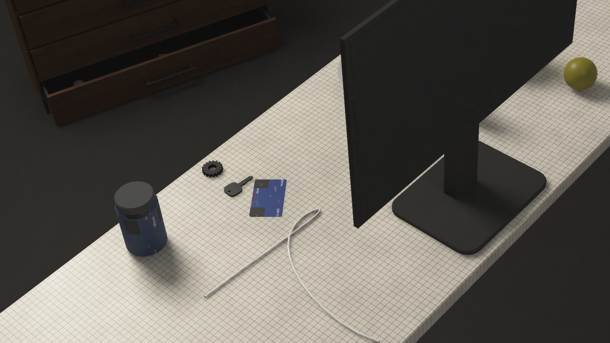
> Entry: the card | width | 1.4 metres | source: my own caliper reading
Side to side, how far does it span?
That 1.4 metres doesn't fit this picture. I'd estimate 0.05 metres.
